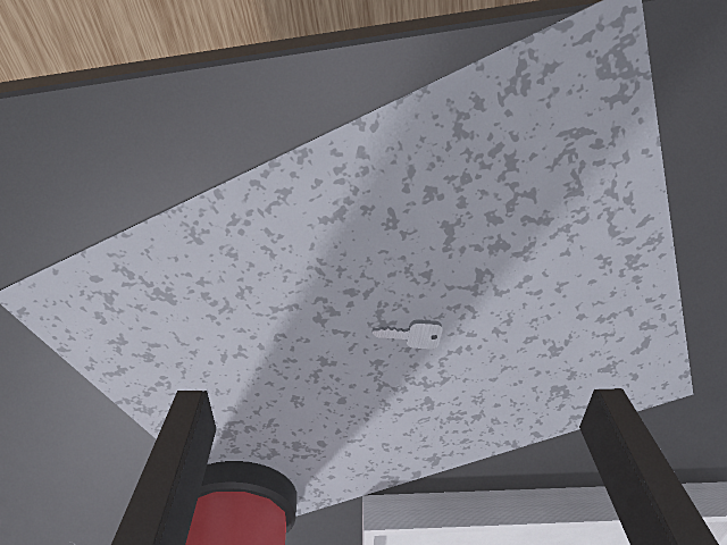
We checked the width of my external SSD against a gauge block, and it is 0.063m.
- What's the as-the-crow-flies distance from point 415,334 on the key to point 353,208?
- I'd say 0.09m.
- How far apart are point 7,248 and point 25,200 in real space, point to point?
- I get 0.033m.
